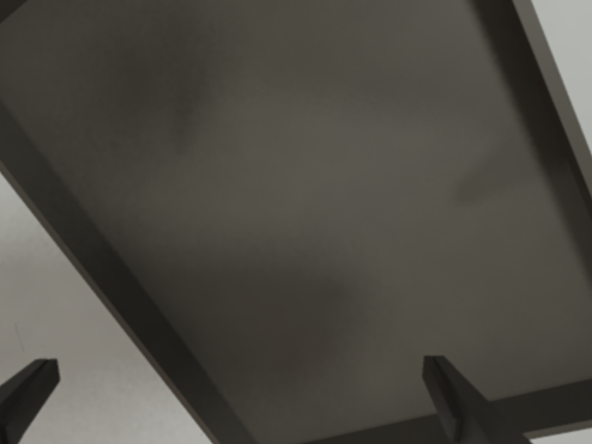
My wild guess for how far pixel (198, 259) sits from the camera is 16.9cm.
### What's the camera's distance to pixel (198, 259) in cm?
about 21.3cm

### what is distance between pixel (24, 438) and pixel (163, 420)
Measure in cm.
about 10.9cm

